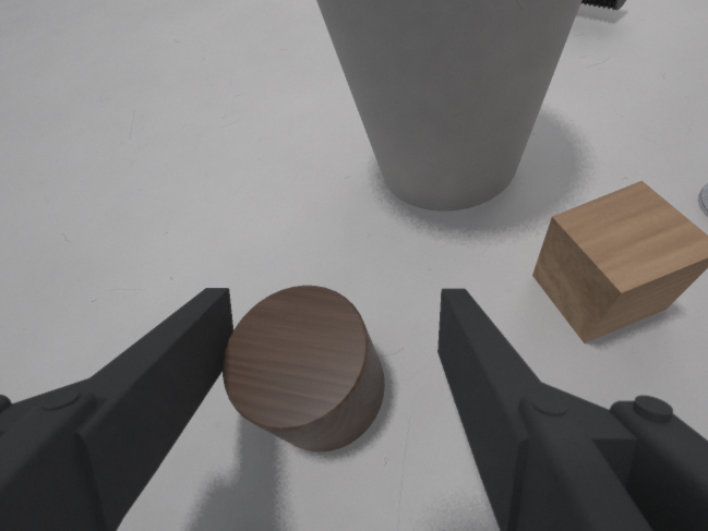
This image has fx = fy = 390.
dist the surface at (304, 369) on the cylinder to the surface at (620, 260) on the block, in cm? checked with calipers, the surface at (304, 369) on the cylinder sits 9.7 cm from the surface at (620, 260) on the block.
9.7 centimeters
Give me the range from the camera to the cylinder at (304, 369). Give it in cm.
about 11.1 centimeters
